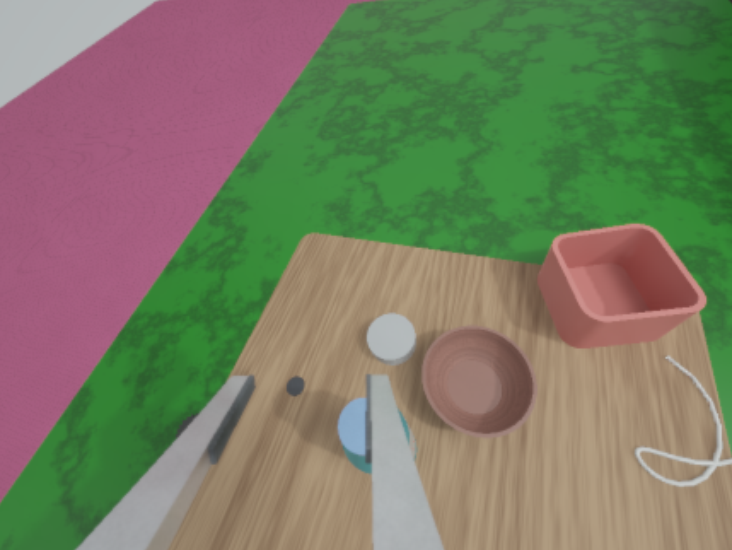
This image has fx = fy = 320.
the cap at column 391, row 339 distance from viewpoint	0.333 m
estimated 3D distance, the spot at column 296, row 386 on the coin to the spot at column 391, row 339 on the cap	0.112 m
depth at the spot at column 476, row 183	0.449 m
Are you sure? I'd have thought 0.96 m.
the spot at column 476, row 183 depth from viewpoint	0.449 m
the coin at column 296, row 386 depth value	0.342 m
